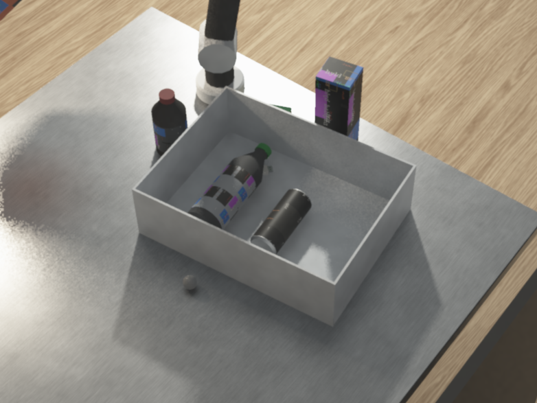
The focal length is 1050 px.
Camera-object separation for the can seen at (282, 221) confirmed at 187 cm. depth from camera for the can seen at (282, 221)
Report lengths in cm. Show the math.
Distance = 187.0 cm (your figure)
No estimate is needed, so the answer is 187.0 cm.
